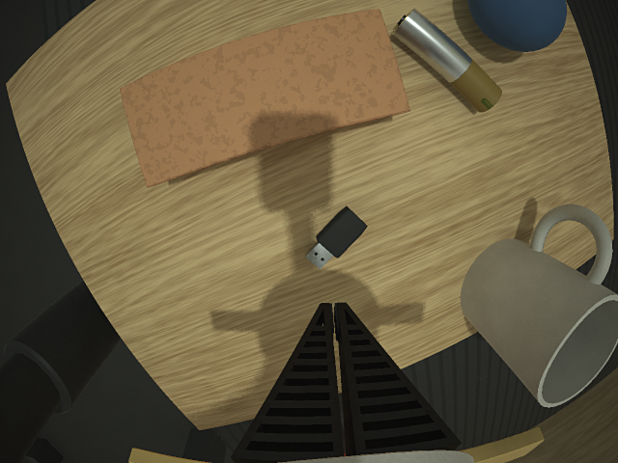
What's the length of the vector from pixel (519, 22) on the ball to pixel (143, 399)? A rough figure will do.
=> about 166 cm
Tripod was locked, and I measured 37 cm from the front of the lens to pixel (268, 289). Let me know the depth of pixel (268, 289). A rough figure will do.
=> 37 cm
